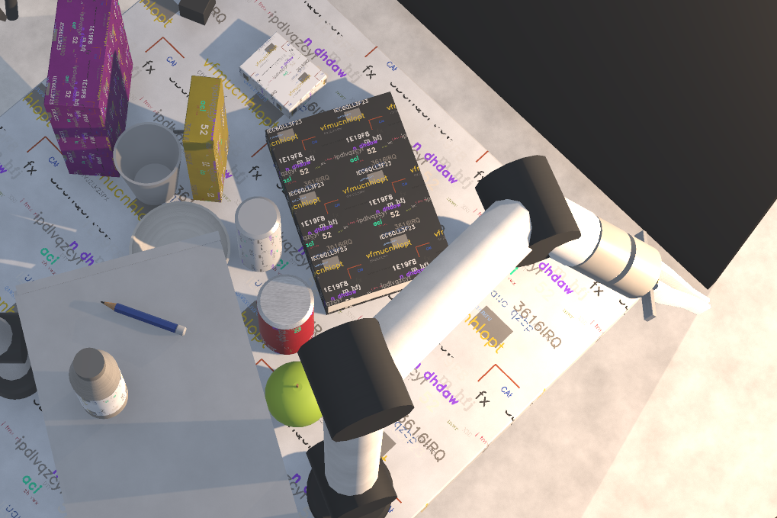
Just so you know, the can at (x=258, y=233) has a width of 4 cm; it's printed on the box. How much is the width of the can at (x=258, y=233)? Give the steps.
True span = 4.0 cm (as stated)
There's nothing to calculate: the width is 4.0 cm.
